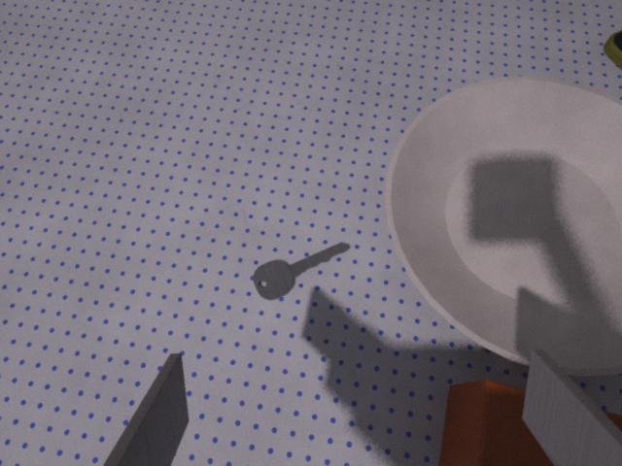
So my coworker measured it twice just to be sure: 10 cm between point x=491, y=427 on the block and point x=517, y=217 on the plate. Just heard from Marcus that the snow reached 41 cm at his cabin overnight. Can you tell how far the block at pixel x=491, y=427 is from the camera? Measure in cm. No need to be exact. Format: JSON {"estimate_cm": 12}
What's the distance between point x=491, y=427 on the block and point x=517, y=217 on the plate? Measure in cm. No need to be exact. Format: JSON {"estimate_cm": 10}
